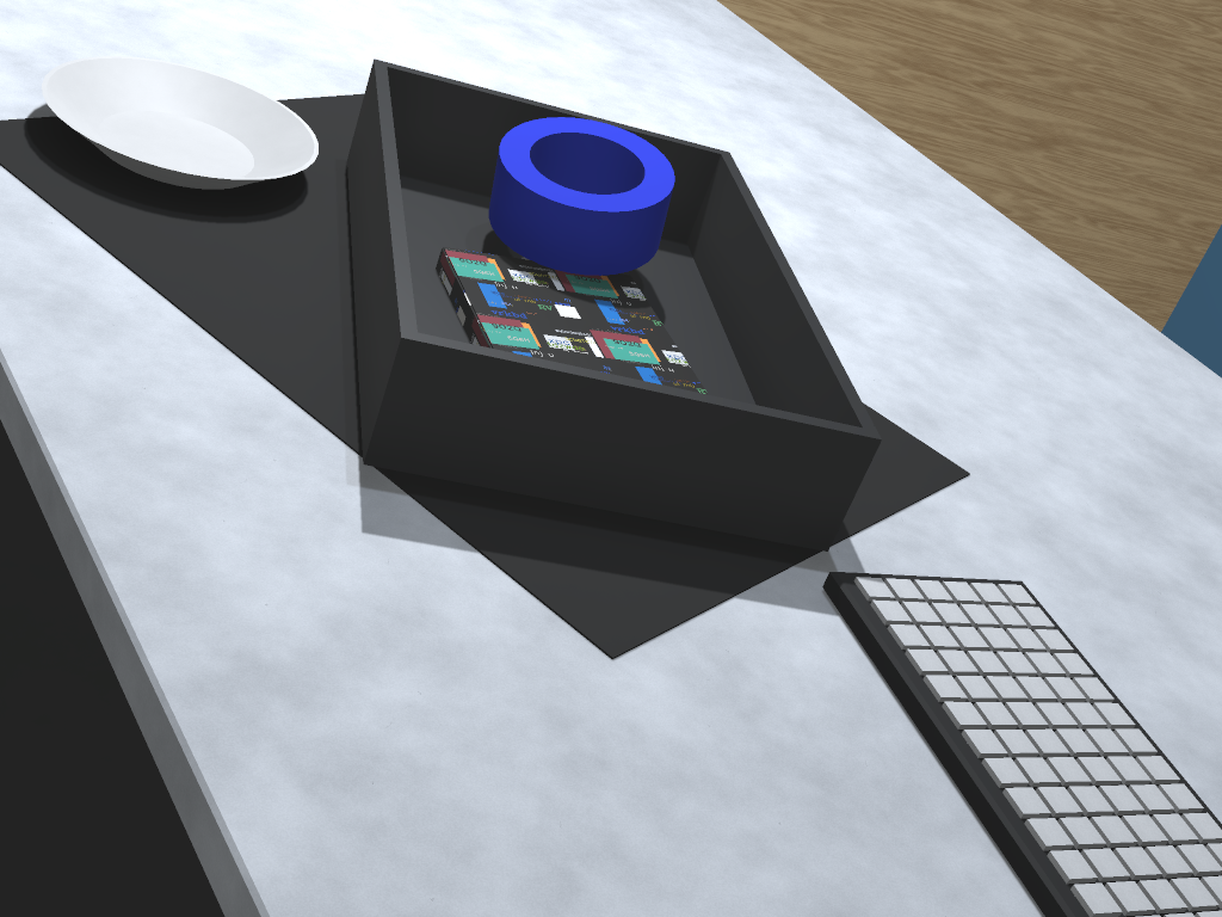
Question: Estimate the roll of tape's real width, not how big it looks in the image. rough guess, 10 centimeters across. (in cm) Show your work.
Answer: Depth ≈ 105.4 cm
Edges: (494, 179), (666, 213)
Apparent size = √((666 − 494)² + (213 − 179)²) = 175 px
Focal length ≈ 1650 px
True size = depth × apparent size ÷ focal length = 105.4 × 175 ÷ 1650 = 11.2 cm
